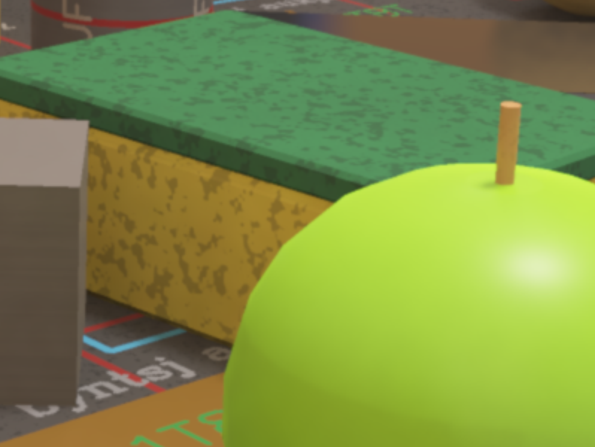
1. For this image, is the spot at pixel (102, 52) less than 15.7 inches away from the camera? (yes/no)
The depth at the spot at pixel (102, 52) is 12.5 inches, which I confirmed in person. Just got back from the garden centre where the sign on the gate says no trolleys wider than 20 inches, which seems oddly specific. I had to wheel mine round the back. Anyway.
Yes
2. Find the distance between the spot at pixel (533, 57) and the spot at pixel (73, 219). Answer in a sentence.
It comes to 6.9 inches.
